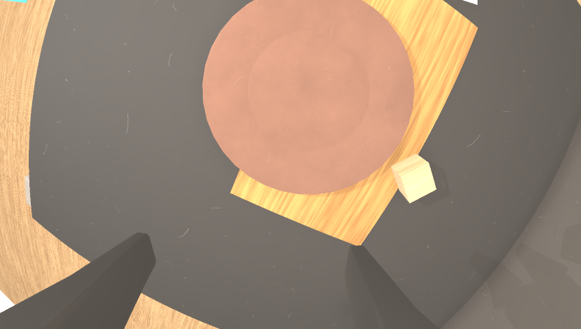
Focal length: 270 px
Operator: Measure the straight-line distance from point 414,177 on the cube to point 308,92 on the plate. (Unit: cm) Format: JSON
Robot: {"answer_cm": 16.9}
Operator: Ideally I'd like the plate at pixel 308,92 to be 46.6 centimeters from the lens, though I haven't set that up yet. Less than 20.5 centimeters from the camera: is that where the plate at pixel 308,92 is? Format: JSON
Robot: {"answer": false}
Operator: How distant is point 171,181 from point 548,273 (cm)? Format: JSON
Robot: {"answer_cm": 66.4}
